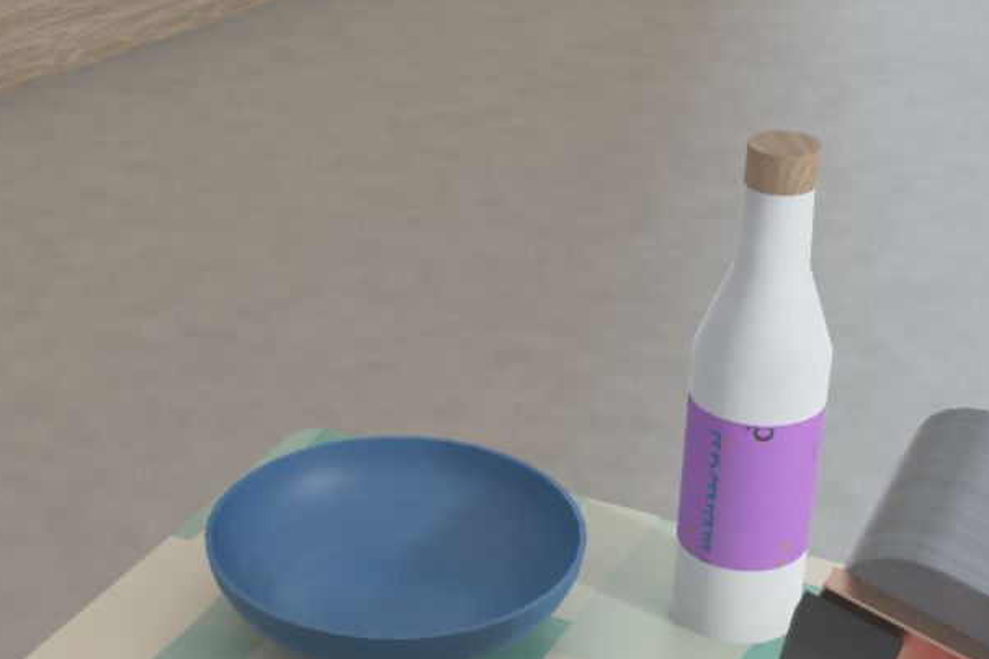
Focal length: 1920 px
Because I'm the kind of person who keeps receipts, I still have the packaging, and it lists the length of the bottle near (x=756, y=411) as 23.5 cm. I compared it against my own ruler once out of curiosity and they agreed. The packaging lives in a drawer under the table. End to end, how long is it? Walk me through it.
Physical size ≈ 23.5 cm (from the question)
Answer: 23.5 cm
